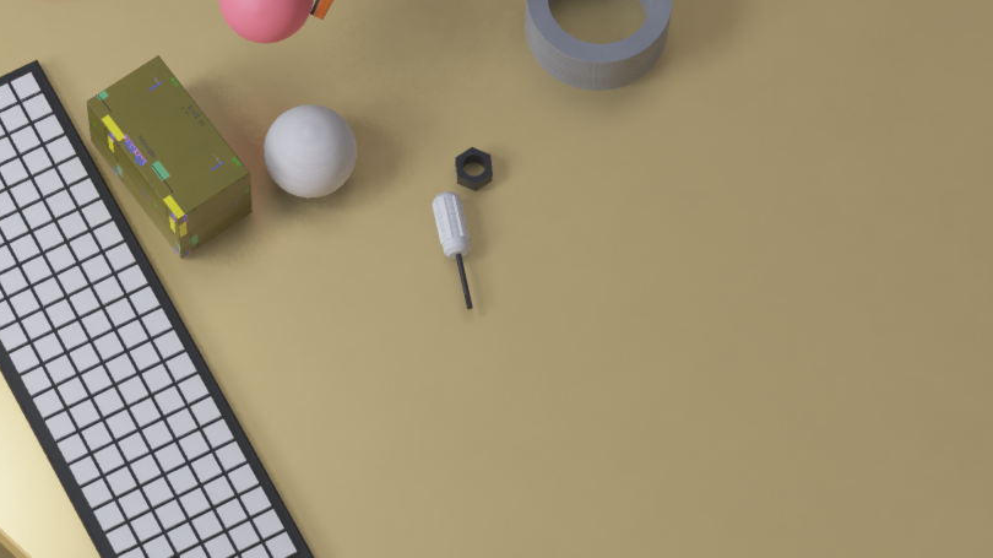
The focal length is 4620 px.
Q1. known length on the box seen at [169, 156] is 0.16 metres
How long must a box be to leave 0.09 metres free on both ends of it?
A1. 0.34 metres

